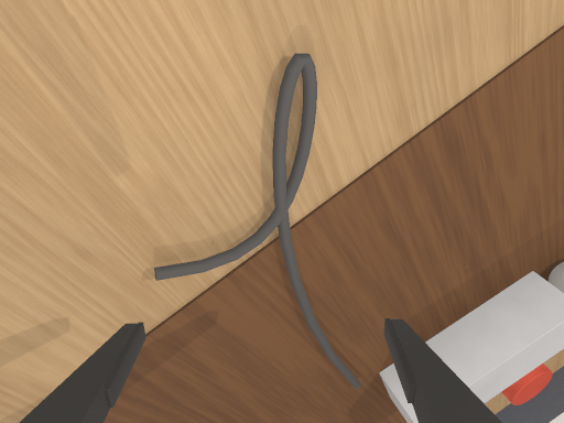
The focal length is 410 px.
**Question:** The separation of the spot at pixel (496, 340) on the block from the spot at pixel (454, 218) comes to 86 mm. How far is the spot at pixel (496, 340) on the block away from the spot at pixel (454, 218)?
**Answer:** 86 mm.

